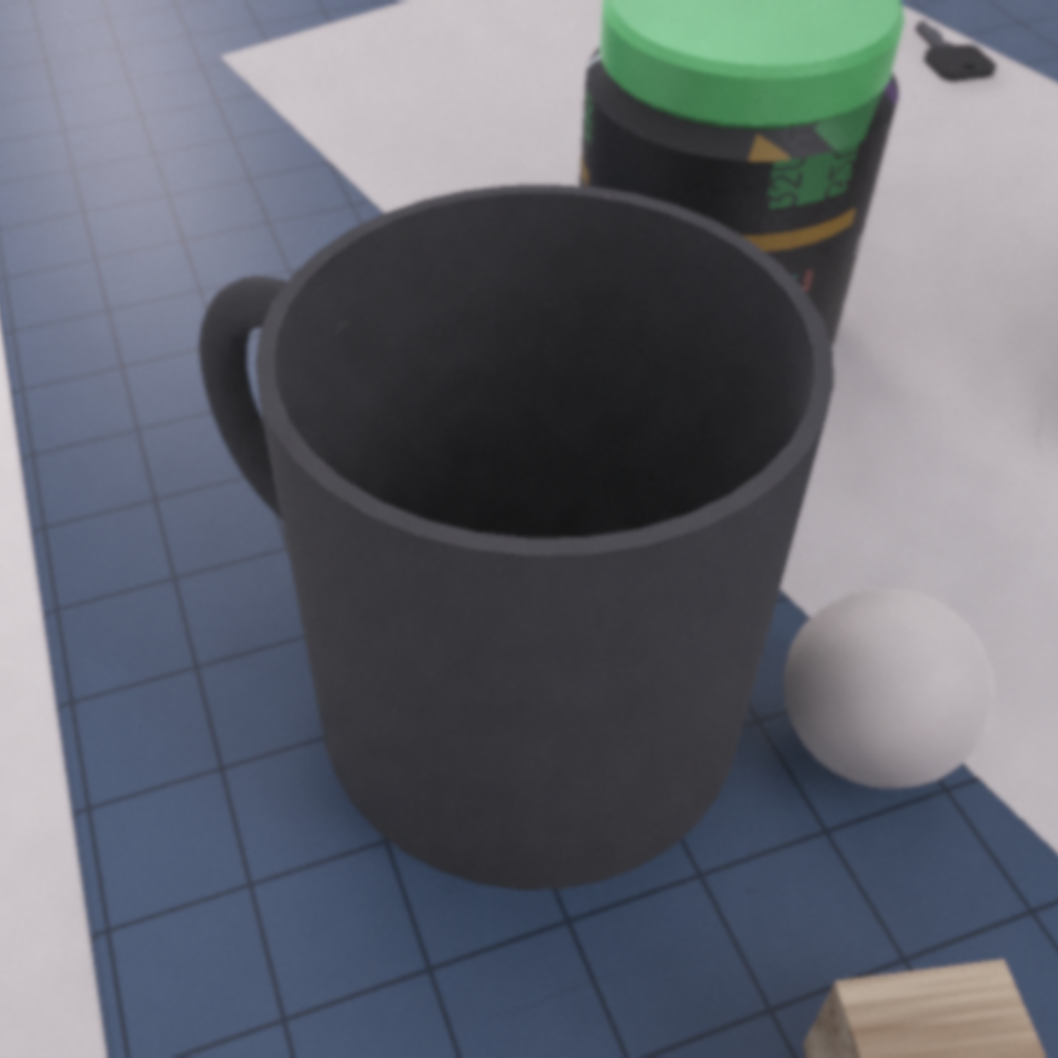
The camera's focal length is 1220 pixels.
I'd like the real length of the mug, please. about 0.132 metres
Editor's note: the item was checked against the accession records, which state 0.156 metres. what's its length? 0.156 metres
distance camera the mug about 0.317 metres
